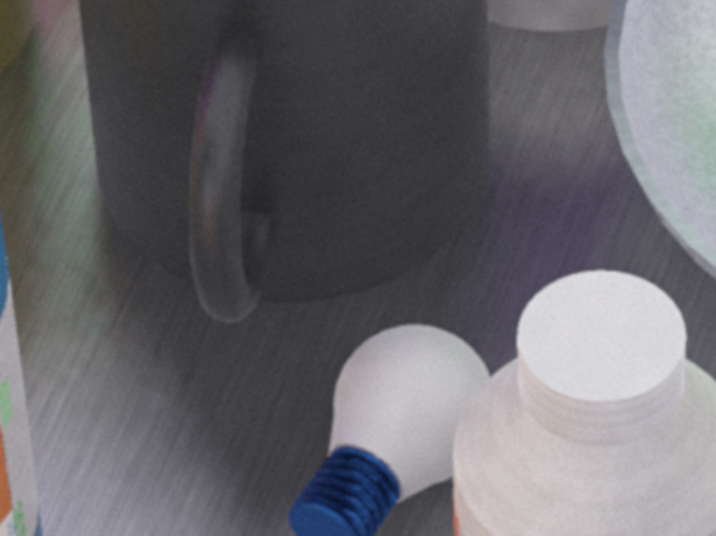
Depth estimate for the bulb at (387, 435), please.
approx. 1039 mm
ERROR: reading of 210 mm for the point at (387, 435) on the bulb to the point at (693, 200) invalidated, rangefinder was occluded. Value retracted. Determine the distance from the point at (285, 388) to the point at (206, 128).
approx. 82 mm
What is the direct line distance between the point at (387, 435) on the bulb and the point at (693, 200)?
approx. 91 mm
